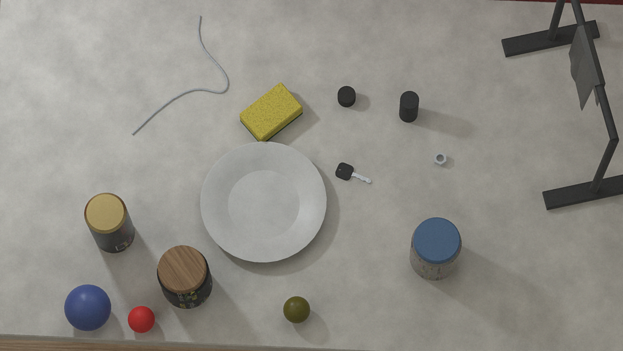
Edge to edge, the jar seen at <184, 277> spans 0.08 m.
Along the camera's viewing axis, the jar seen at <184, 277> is 2.76 m out.
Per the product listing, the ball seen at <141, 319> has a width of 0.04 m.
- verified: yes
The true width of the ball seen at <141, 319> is 0.04 m.
